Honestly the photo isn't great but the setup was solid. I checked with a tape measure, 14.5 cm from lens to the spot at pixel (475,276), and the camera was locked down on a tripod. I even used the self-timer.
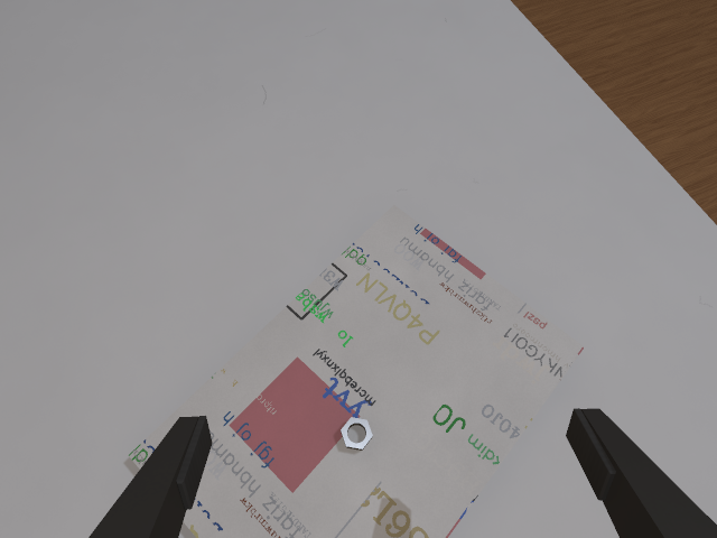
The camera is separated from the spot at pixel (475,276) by 14.5 cm.
